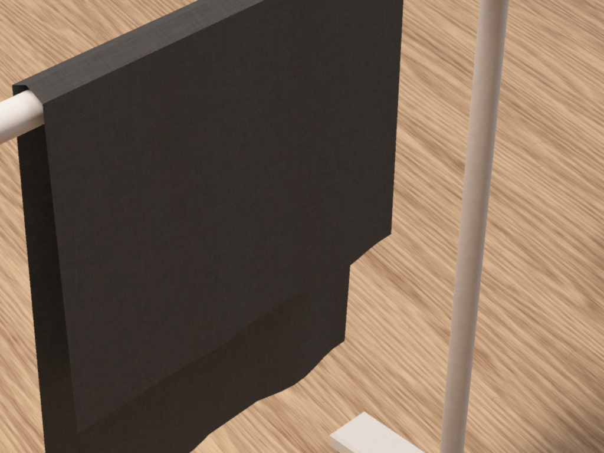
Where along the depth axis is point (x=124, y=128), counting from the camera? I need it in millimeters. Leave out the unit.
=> 649
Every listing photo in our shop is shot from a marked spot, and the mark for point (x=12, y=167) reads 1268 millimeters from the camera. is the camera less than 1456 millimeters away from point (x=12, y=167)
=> yes
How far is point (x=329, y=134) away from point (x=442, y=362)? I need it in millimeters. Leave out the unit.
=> 392
